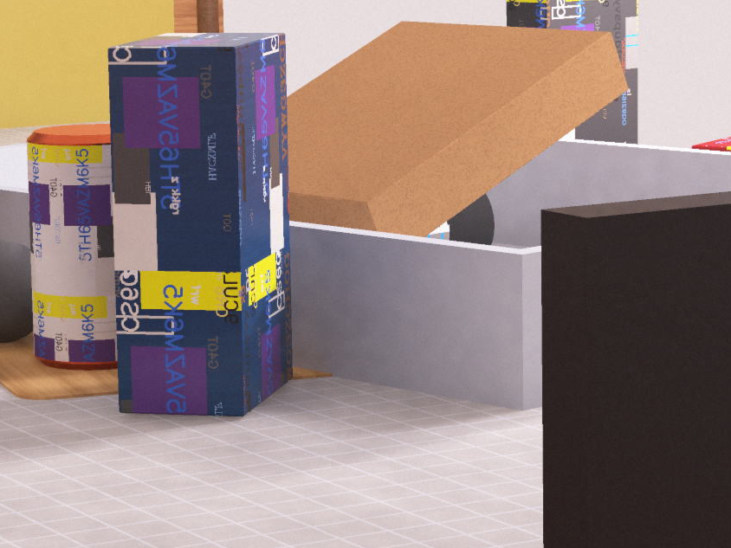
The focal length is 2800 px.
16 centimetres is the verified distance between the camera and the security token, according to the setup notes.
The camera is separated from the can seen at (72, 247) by 143 centimetres.
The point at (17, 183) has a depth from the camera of 184 centimetres.
